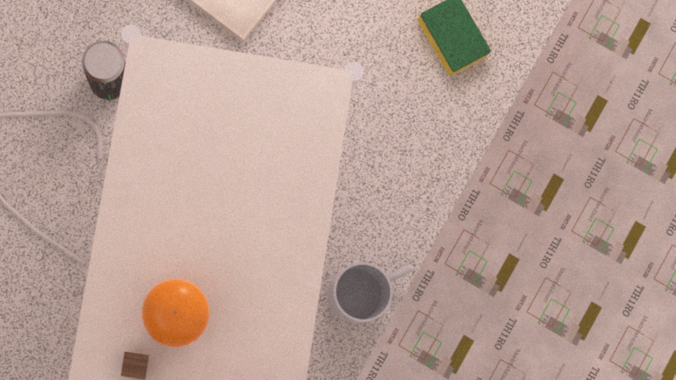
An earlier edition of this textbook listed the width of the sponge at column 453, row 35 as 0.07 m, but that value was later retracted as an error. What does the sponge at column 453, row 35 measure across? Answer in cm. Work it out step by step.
Depth ≈ 190.8 cm
Endpoints: (432, 47), (474, 22)
Apparent size = sqrt((474 - 432)^2 + (47 - 22)^2) = 49 px
Focal length ≈ 1460 px
Real size = depth * apparent size / focal length = 190.8 * 49 / 1460 = 6.4 cm
